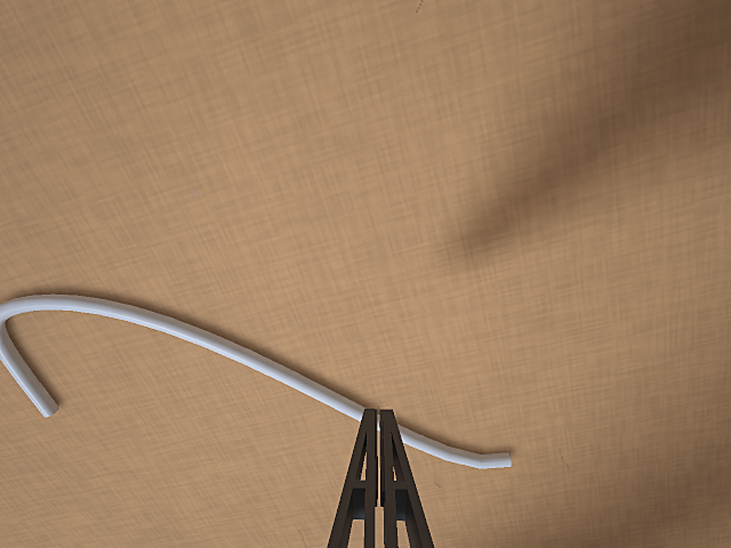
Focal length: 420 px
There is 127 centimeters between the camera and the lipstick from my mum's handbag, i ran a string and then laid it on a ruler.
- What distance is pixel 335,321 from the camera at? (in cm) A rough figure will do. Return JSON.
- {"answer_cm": 18}
